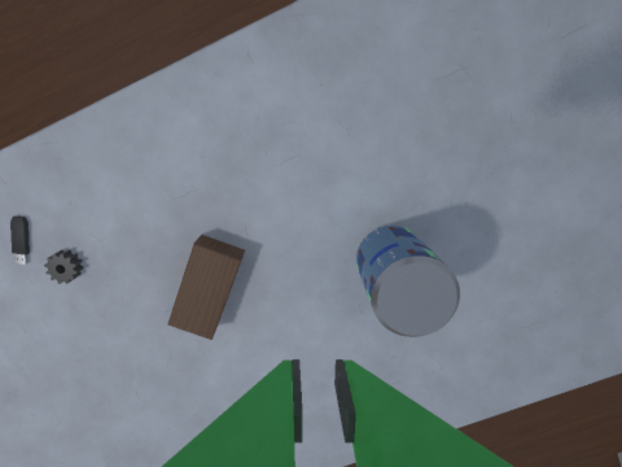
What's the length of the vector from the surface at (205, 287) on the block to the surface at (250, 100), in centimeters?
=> 19.4 centimeters
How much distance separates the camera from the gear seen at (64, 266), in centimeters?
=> 43.1 centimeters
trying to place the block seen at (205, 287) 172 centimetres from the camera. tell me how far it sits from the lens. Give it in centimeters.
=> 42.1 centimeters
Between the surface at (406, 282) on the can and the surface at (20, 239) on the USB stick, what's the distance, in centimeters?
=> 40.4 centimeters
